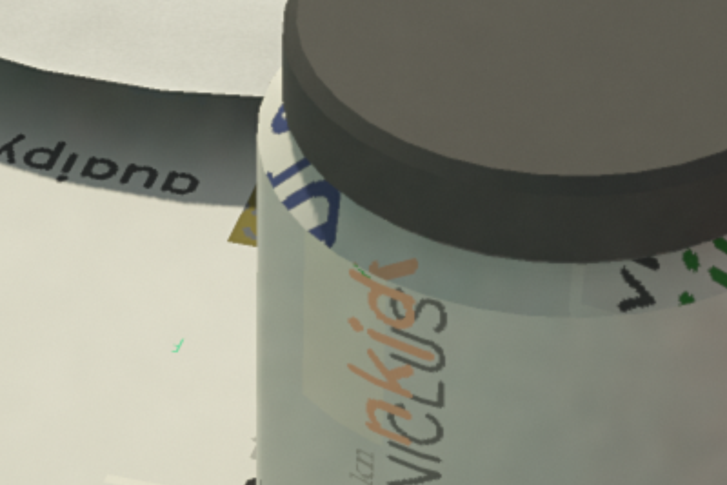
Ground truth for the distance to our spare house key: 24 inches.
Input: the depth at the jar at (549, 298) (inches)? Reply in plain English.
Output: Approximately 26 inches.
